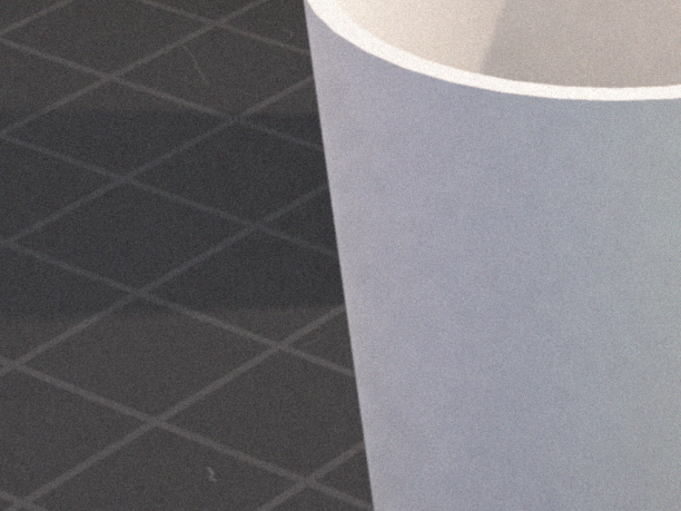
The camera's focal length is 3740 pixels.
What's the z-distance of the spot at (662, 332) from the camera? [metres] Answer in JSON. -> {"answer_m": 0.416}
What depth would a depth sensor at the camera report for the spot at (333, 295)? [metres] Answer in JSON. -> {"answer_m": 0.581}
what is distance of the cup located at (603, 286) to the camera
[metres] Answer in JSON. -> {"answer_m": 0.412}
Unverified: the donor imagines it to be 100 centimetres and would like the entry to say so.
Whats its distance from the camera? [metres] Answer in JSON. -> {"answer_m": 0.412}
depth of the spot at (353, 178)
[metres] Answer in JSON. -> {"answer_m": 0.425}
